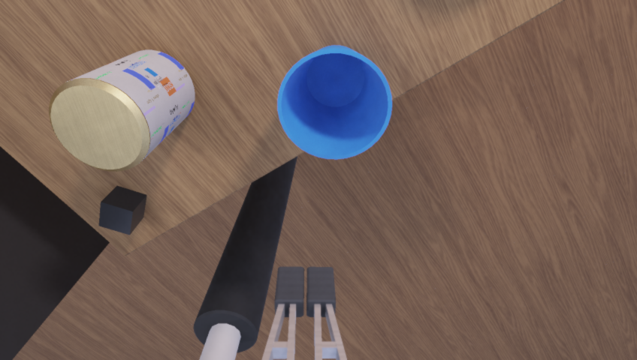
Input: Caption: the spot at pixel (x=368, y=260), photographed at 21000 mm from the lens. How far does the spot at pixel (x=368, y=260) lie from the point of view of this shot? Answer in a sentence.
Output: I think there's been a mix-up: it looks like 1395 mm, not 21000 mm.
